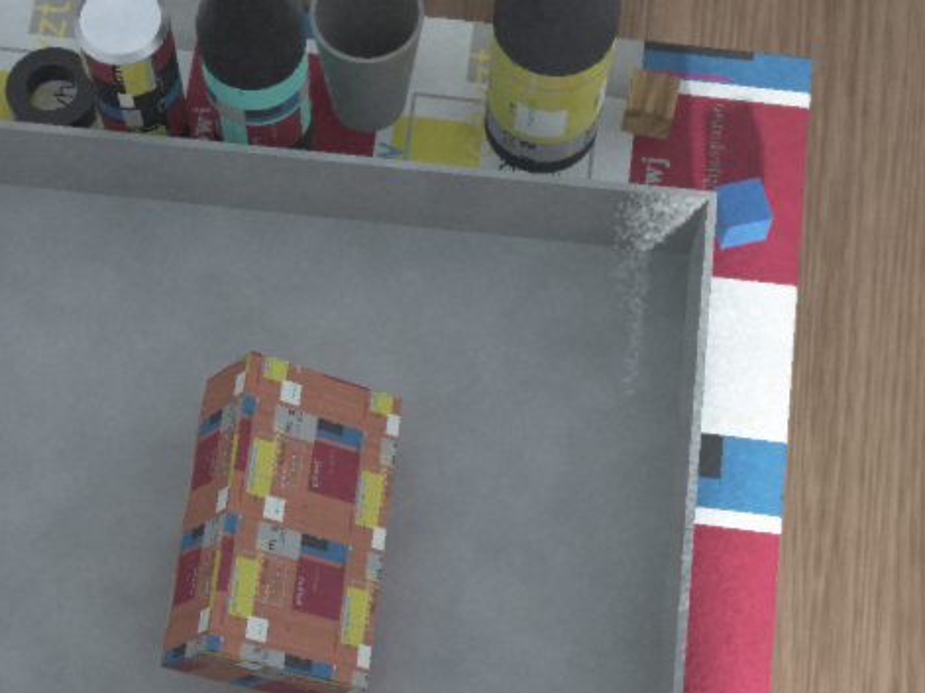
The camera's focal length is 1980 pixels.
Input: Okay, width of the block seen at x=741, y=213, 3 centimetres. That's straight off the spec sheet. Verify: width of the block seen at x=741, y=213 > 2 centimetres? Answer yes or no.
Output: yes
